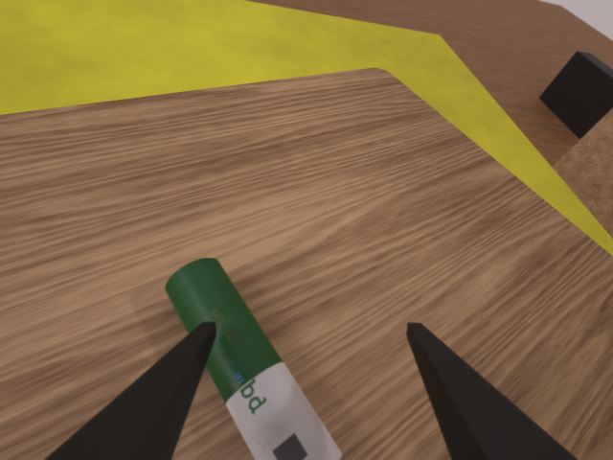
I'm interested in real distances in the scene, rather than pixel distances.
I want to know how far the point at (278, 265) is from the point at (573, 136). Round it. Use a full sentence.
The distance from the point at (278, 265) to the point at (573, 136) is 2.73 meters.

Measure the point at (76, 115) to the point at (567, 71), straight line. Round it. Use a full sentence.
Going straight from the point at (76, 115) to the point at (567, 71) covers 2.93 meters.

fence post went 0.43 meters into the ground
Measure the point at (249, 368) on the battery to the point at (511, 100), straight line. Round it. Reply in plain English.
Straight-line distance, the point at (249, 368) on the battery to the point at (511, 100): 2.79 meters.

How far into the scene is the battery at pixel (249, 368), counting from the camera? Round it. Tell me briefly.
The depth at the battery at pixel (249, 368) is 0.08 meters.

